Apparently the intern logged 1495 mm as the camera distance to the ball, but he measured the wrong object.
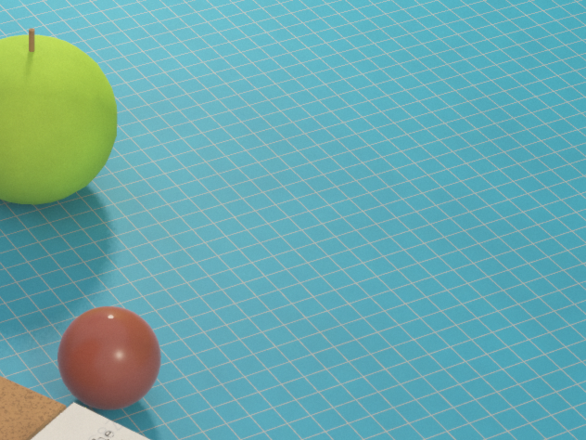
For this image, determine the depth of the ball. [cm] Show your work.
Actual size ≈ 3.9 cm
Edges: (57, 358), (160, 358)
Size in pixels = 160 − 57 = 103 px
Focal length ≈ 2240 px
Distance from the camera = focal length × actual size / size in pixels = 2240 × 3.9 / 103 = 84.8 cm
